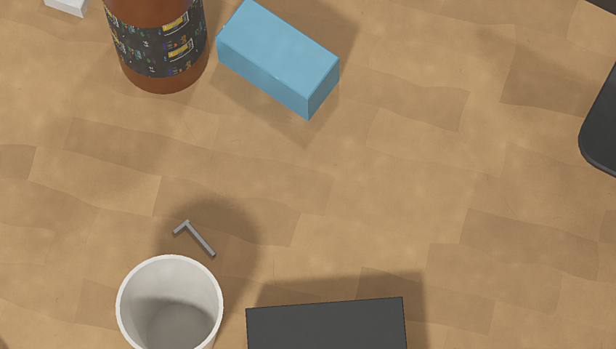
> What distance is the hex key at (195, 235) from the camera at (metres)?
Its depth is about 1.62 m.
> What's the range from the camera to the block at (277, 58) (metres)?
I'd say 1.61 m.
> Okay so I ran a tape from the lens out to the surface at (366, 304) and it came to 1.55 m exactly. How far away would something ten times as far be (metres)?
That would be 15.5 m.
